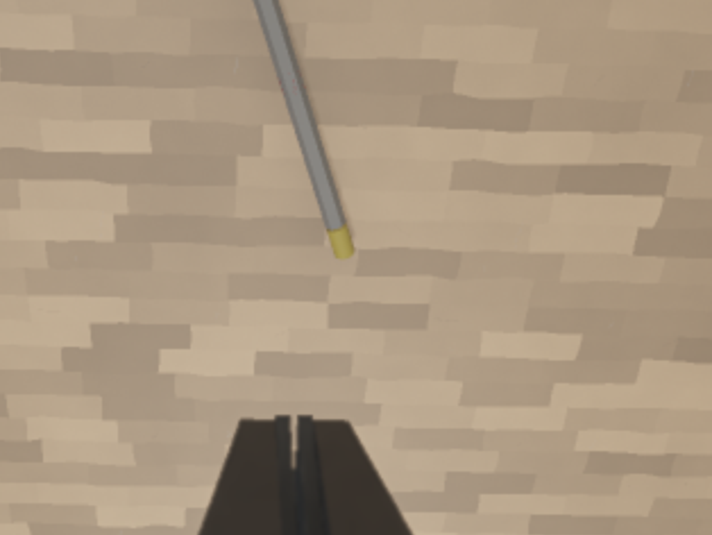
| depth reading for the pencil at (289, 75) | 32 cm. |
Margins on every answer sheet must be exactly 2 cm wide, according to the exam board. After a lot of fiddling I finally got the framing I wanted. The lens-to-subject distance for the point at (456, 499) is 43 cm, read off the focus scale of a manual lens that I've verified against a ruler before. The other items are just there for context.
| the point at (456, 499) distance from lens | 43 cm. |
